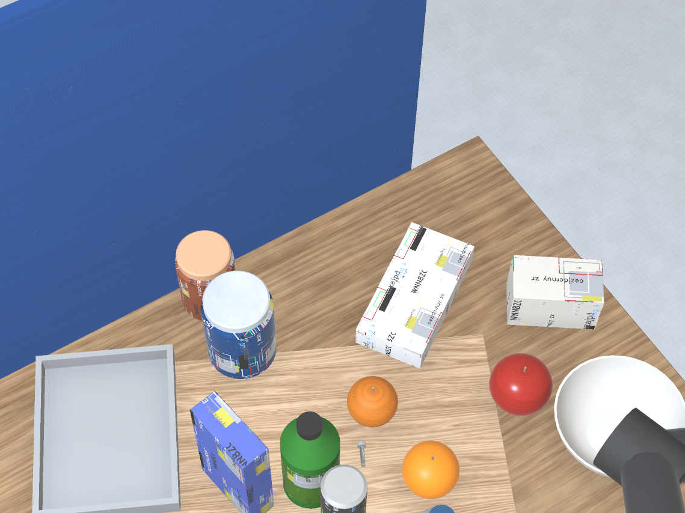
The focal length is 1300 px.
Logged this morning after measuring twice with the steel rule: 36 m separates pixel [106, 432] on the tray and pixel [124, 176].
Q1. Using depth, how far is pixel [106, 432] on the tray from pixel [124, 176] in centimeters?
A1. Roughly 36 cm. The 36 m figure must have the wrong number or unit.

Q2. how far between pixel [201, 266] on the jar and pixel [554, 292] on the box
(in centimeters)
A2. Approx. 45 cm

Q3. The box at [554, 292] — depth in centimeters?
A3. Approx. 168 cm

